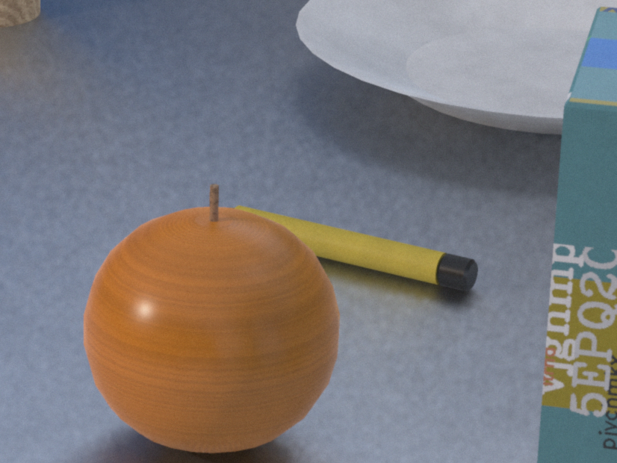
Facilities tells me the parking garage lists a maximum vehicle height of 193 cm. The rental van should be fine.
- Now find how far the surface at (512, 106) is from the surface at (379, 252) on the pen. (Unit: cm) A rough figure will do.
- approx. 17 cm
